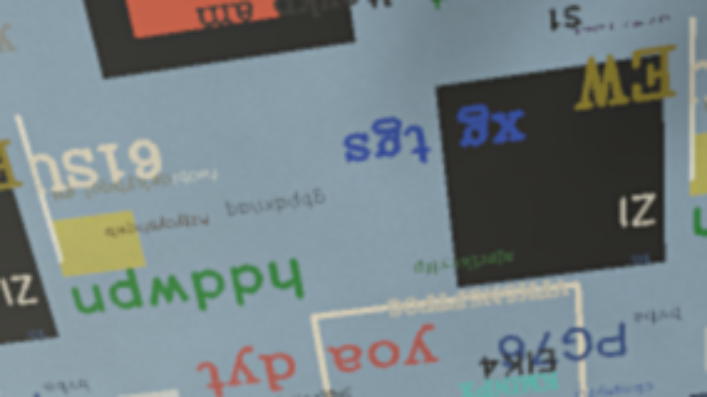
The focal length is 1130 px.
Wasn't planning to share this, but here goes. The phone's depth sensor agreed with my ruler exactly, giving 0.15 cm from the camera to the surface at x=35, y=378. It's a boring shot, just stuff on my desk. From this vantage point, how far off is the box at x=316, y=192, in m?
roughly 0.14 meters

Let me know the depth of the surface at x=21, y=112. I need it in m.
roughly 0.135 meters

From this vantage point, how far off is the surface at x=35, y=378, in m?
It looks closer to 0.151 meters, so I'd double-check that 0.15 cm.

